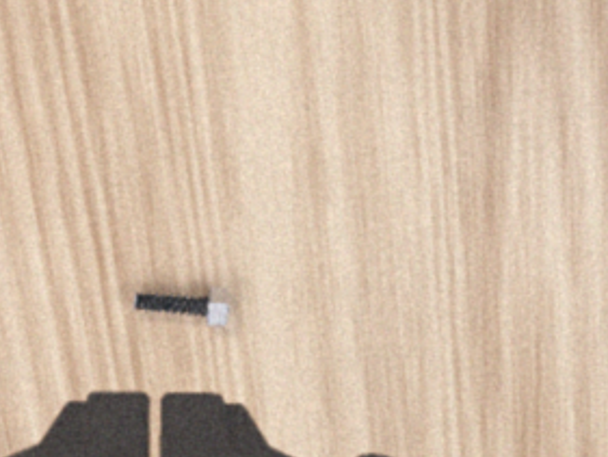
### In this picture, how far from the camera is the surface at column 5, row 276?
Approximately 23.9 cm.

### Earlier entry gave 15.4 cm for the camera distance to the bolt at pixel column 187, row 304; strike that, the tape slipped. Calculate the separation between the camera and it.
Close to 24 cm.

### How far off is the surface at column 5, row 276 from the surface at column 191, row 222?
About 4.9 cm.

